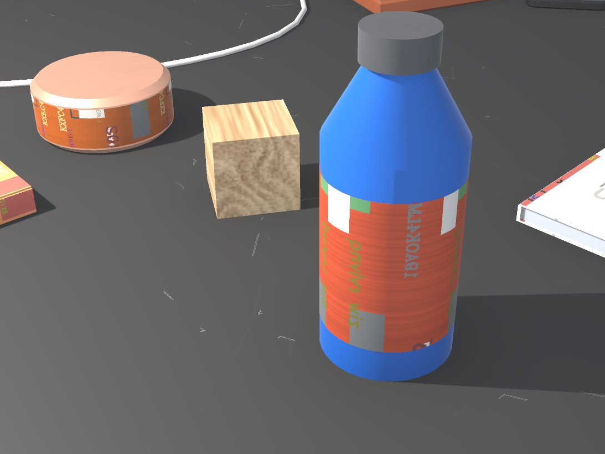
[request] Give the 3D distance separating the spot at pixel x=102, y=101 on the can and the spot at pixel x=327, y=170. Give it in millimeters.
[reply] 234 mm.
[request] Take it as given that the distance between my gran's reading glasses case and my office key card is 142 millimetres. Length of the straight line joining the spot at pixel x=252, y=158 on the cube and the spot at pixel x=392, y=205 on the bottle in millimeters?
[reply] 153 mm.
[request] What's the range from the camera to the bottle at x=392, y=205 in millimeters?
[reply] 329 mm.
